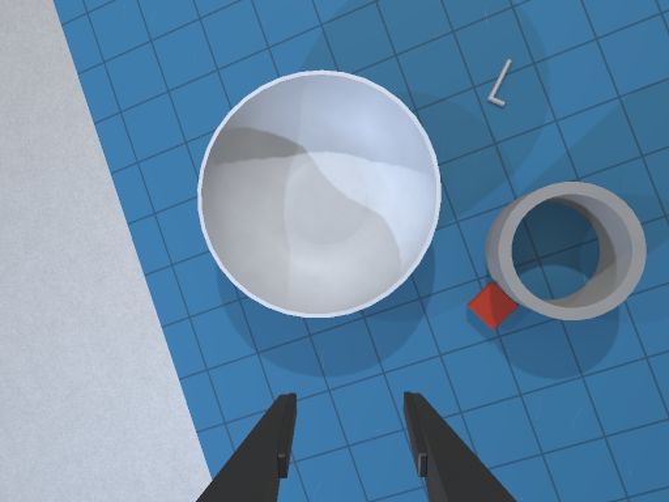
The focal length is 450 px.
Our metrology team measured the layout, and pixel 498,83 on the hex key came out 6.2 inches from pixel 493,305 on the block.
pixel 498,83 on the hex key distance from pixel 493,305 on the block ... 6.2 inches
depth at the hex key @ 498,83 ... 12.6 inches
